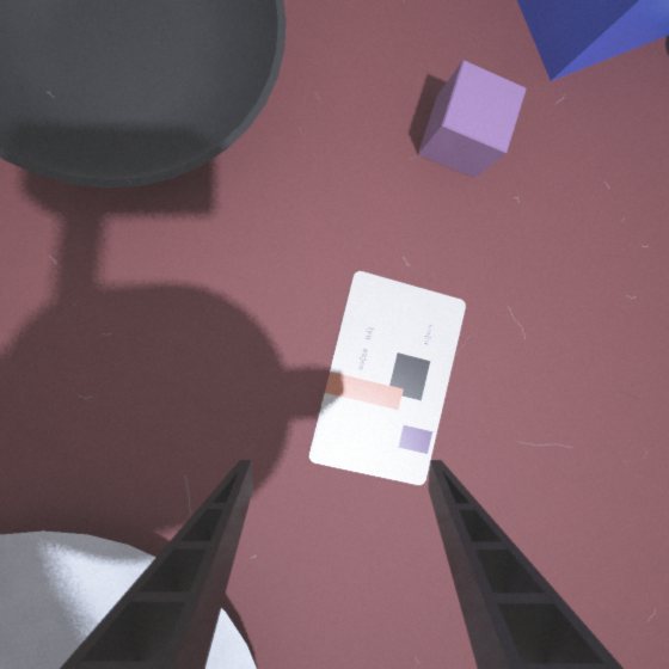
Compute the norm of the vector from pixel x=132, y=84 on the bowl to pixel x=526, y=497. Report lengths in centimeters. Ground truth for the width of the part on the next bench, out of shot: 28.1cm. 24.9
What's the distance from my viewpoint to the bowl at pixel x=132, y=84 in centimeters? 19.1
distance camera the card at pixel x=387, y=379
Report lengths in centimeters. 20.9
